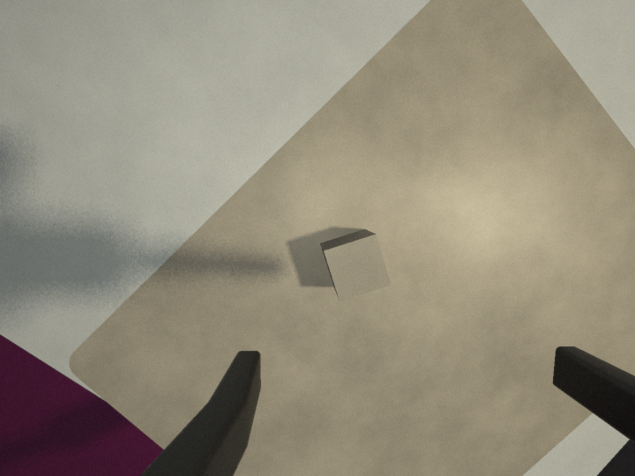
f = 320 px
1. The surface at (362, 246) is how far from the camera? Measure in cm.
about 20.9 centimeters
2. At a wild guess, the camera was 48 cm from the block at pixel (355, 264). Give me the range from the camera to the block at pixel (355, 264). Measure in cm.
about 21 centimeters
